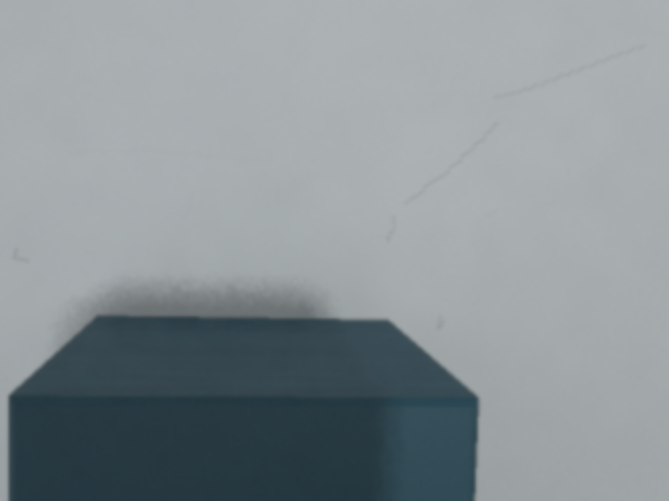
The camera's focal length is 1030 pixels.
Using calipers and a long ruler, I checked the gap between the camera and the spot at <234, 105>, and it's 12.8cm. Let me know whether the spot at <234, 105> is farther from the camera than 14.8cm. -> no
